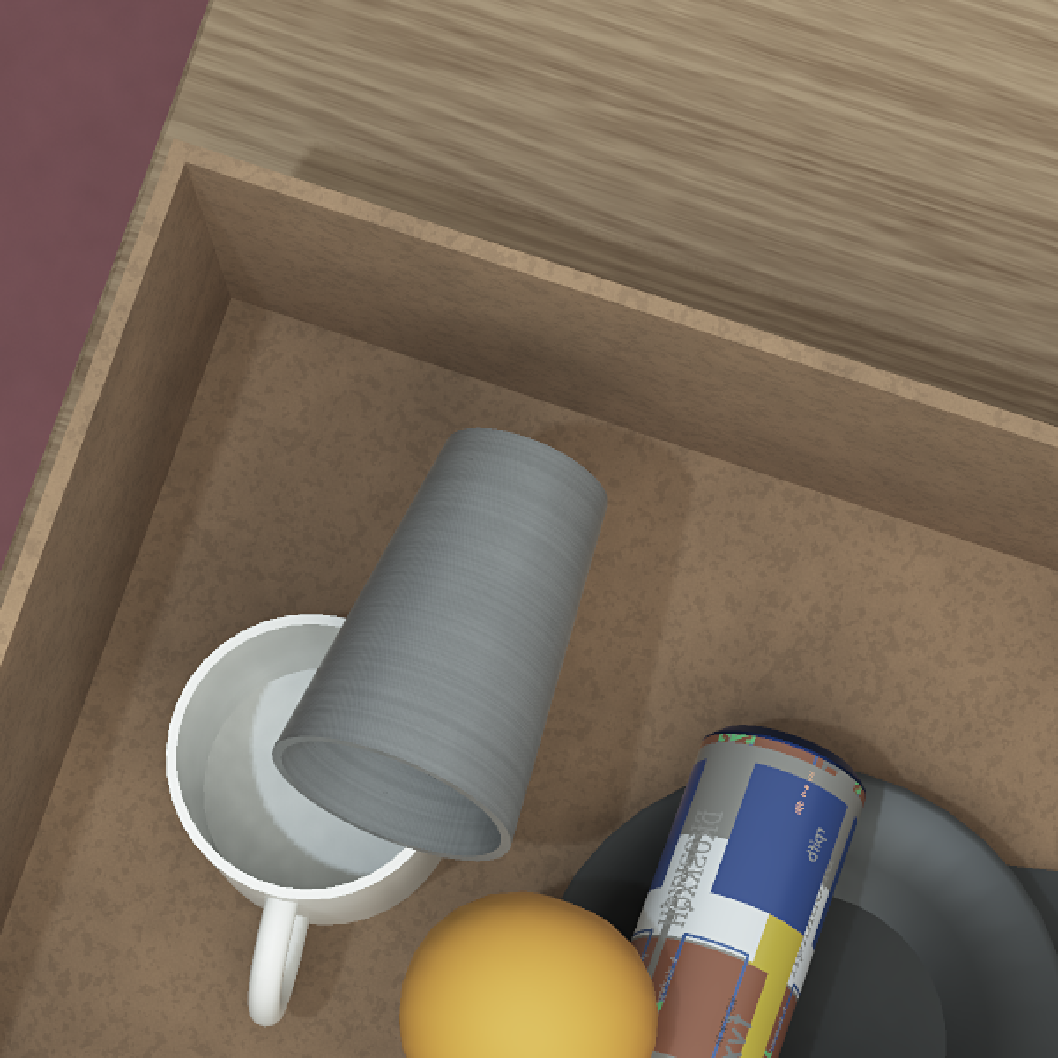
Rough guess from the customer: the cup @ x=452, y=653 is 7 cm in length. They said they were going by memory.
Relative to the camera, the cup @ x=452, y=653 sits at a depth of 110 cm.
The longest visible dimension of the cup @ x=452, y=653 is 13 cm.
